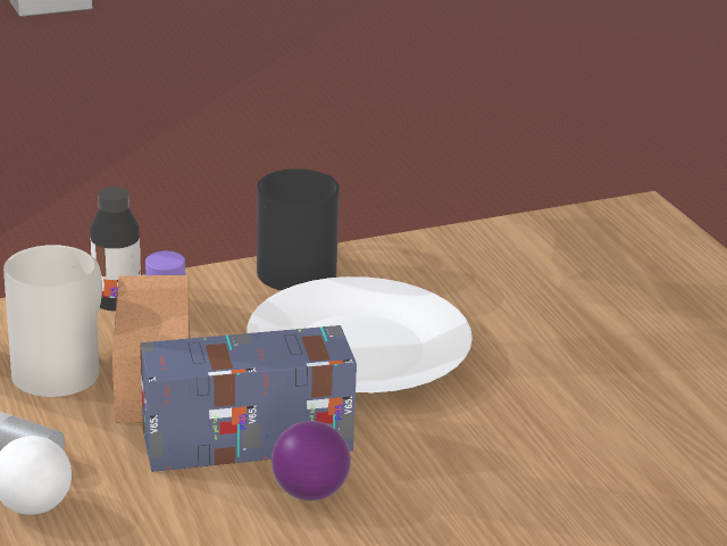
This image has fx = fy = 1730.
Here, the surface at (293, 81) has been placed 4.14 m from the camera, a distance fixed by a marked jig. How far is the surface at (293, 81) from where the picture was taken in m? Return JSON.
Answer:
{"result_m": 4.14}
